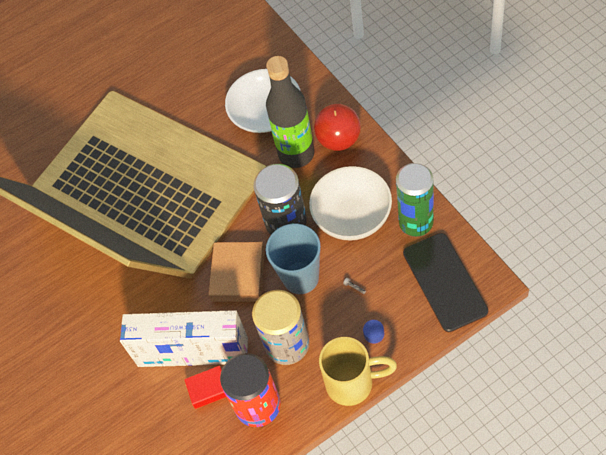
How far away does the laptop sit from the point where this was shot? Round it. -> 1.6 meters
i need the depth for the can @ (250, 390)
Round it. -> 1.3 meters
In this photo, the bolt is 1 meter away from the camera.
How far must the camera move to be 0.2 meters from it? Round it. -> 0.8 meters
